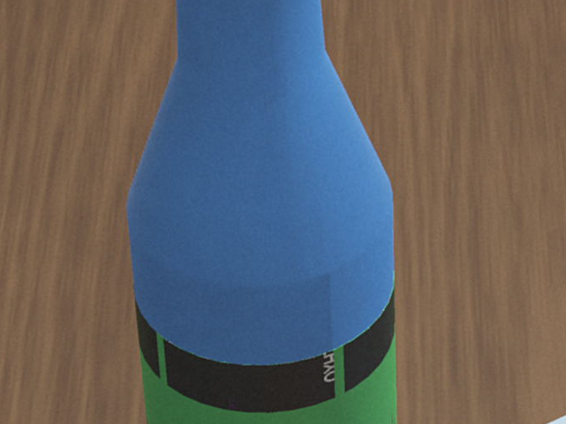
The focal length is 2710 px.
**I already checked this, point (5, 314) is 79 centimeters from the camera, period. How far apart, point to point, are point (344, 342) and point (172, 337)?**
~3.8 centimeters

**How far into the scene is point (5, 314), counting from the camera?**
79 centimeters

